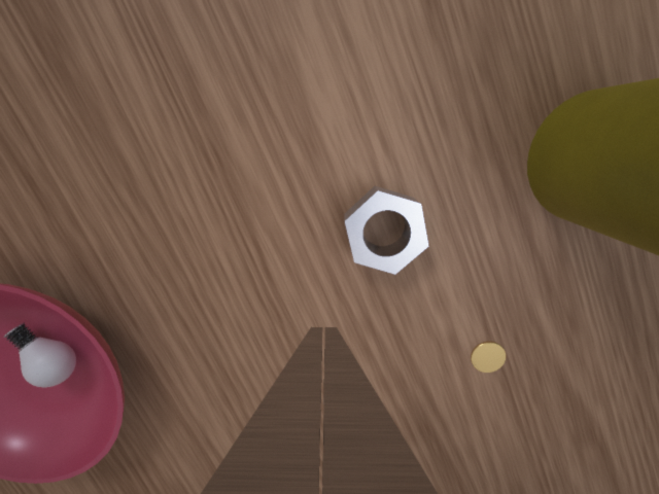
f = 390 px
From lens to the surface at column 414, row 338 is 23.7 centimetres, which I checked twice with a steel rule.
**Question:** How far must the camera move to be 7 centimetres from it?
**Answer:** Going by the figure you gave, it's 16.7 centimetres.

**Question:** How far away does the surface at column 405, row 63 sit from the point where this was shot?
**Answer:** The depth at the surface at column 405, row 63 is 19.6 centimetres.

